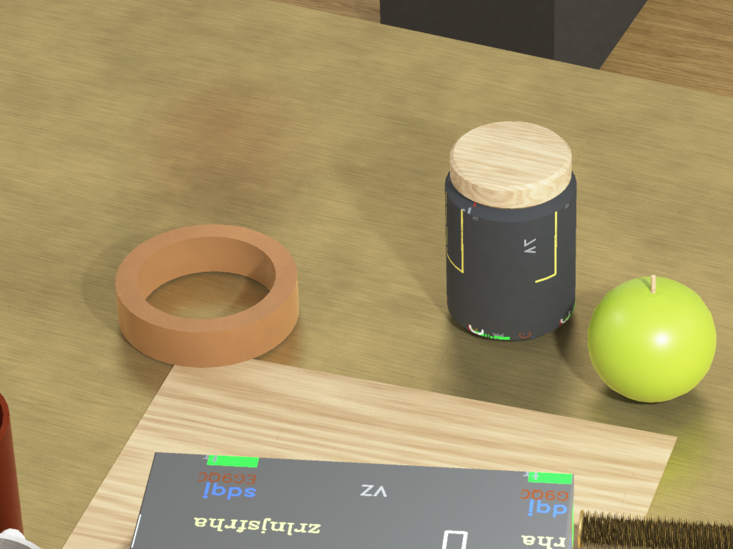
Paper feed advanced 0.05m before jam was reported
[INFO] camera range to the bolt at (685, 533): 1.62m
